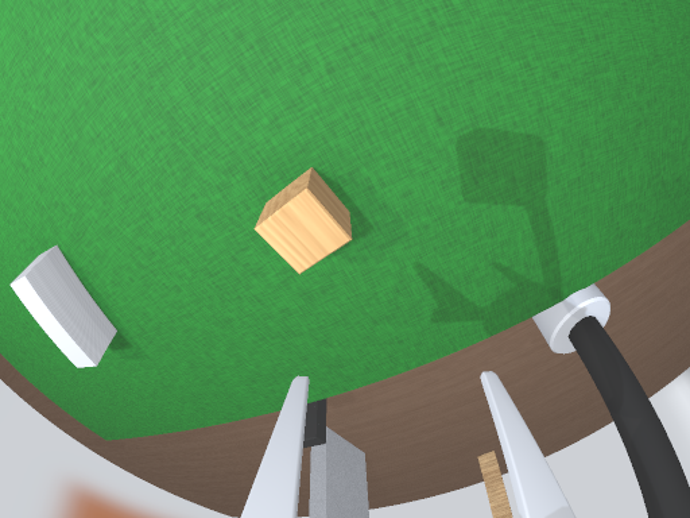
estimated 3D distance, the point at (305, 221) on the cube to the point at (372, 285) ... 104 millimeters
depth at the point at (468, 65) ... 173 millimeters
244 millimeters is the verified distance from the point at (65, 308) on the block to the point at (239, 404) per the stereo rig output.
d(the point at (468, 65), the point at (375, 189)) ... 109 millimeters
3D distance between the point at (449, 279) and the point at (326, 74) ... 191 millimeters
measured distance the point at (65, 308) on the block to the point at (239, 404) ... 244 millimeters
